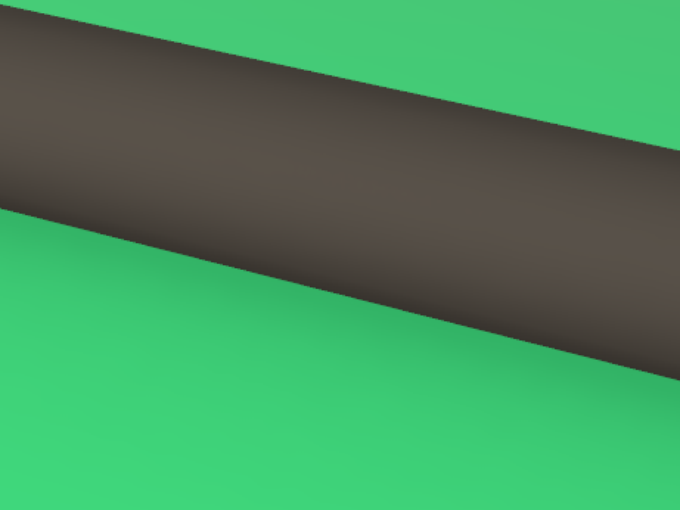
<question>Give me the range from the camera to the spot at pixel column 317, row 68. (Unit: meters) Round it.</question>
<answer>0.29 metres</answer>
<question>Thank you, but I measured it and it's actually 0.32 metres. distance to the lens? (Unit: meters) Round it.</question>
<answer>0.32 metres</answer>
